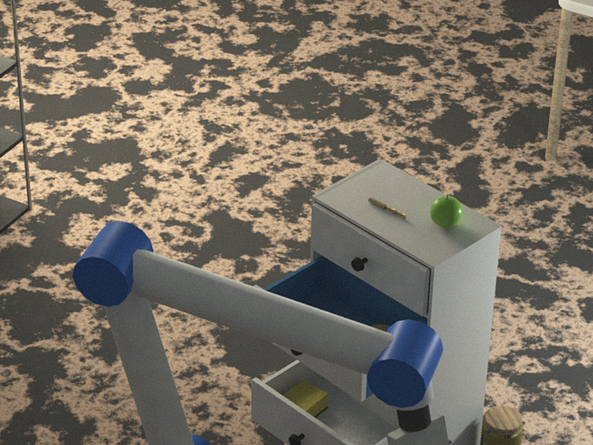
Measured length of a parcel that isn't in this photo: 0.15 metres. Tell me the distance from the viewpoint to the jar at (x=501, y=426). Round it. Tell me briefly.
About 3.6 metres.
